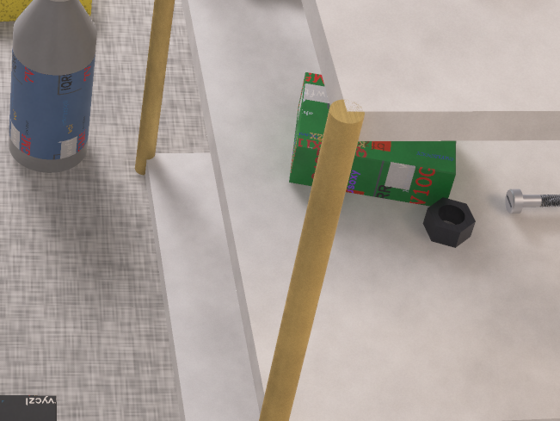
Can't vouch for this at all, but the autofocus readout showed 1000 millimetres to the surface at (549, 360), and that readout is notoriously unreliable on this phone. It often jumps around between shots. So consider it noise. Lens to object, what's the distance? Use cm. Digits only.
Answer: 89.6
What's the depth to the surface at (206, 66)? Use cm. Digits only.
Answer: 103.1
